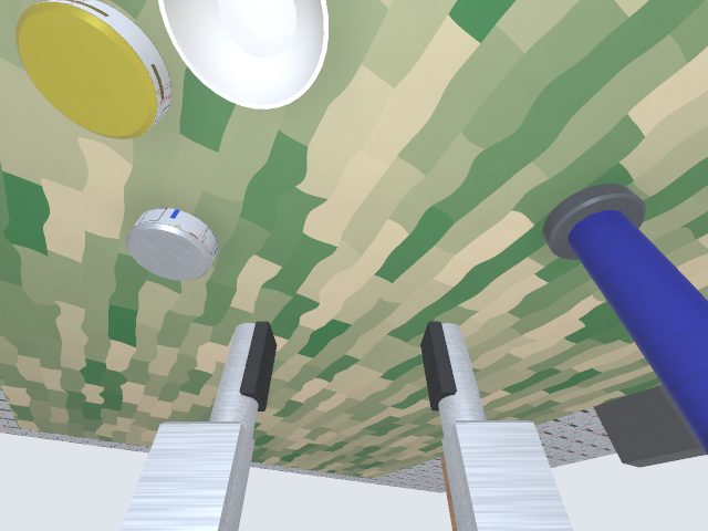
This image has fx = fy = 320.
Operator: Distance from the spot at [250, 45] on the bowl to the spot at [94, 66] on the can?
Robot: 104 mm
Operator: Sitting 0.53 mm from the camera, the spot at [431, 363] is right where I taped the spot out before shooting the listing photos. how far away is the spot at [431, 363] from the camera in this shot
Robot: Roughly 112 mm. The 0.53 mm figure must have the wrong number or unit.
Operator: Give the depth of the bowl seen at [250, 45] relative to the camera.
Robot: 231 mm
